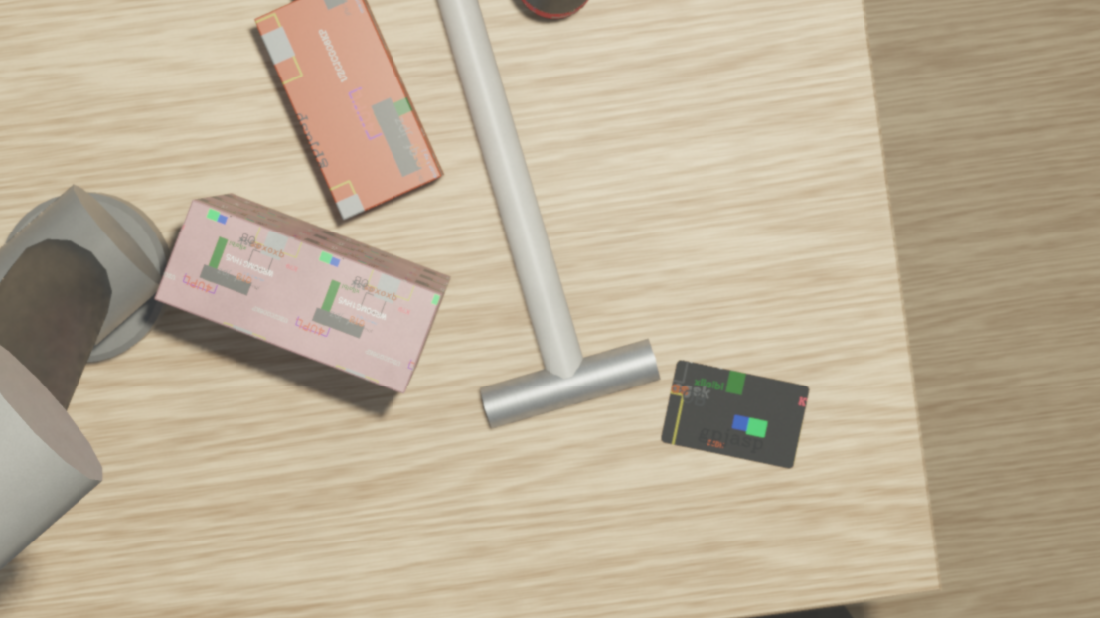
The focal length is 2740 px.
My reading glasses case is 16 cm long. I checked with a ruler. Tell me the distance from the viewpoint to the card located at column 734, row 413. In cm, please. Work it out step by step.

Physical span ≈ 8.5 cm
Endpoints: (669, 400), (801, 427)
Apparent span = √((801 - 669)² + (427 - 400)²) = 135 px
Depth = focal length · physical span / apparent span = 2740 · 8.5 / 135 = 172.5 cm
